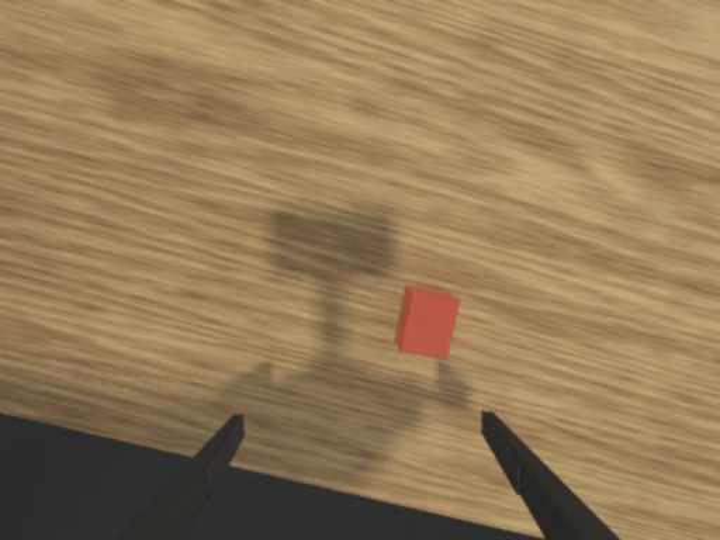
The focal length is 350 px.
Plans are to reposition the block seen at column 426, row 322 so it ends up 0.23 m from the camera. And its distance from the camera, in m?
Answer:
0.217
